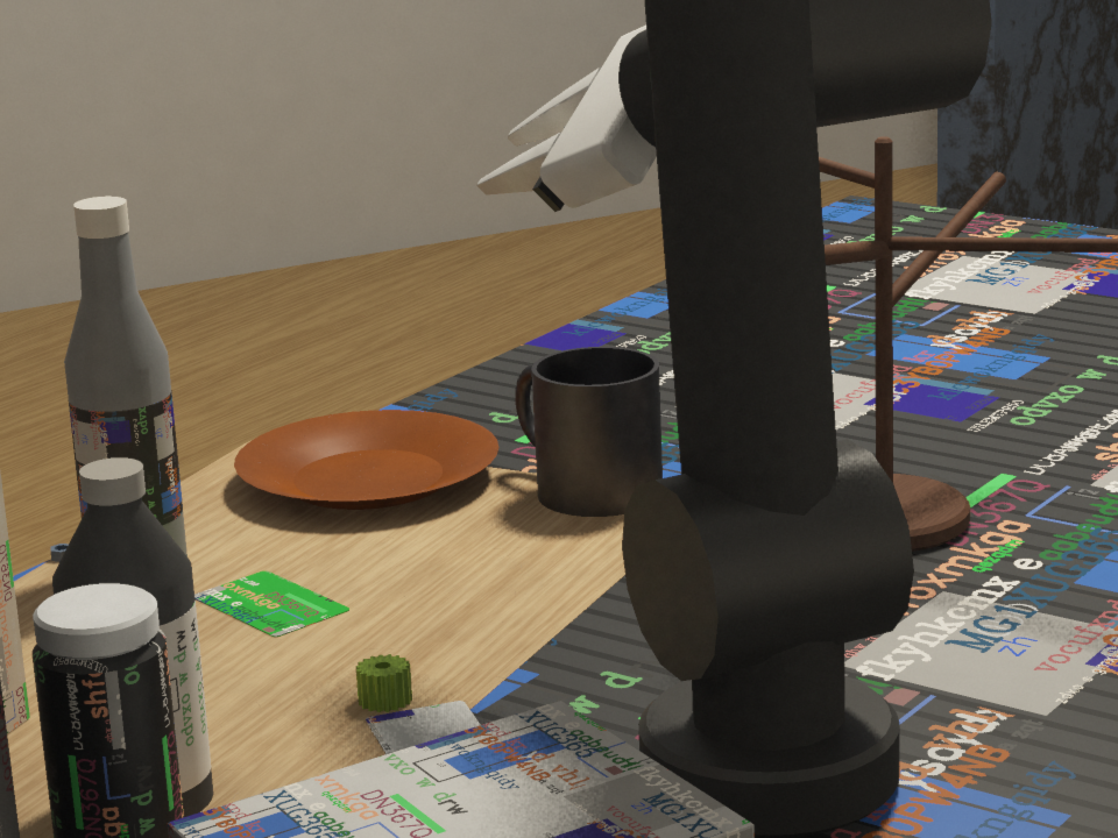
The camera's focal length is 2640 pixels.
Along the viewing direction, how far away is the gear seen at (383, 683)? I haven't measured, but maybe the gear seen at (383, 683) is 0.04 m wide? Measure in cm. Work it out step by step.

Actual size ≈ 2.8 cm
Opposite edges: (358, 685), (410, 681)
Apparent size = √((410 - 358)² + (685 - 681)²) = 52 px
Distance = focal length · actual size / apparent size = 2640 · 2.8 / 52 = 142.2 cm
